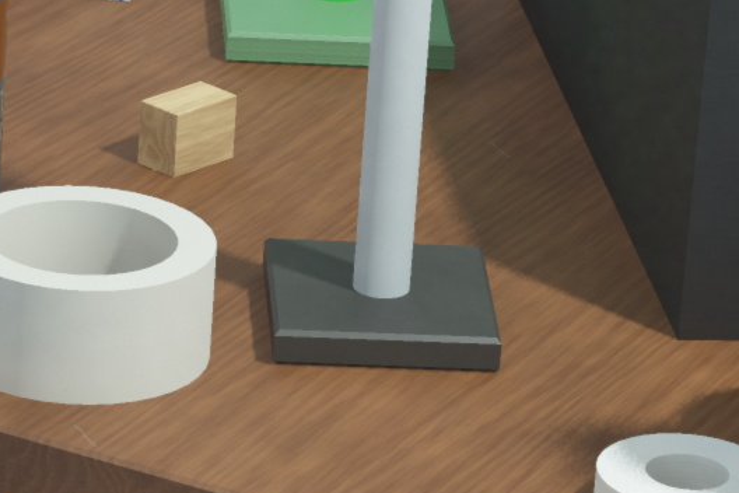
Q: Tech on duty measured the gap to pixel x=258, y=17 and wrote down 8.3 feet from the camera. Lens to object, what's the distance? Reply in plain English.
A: Relative to the camera, pixel x=258, y=17 sits at a depth of 8.3 feet.
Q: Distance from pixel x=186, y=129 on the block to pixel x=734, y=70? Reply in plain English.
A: Pixel x=186, y=129 on the block and pixel x=734, y=70 are 0.9 feet apart.
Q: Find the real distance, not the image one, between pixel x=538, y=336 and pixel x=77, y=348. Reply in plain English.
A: The vector from pixel x=538, y=336 to pixel x=77, y=348 has a length of 0.7 feet.
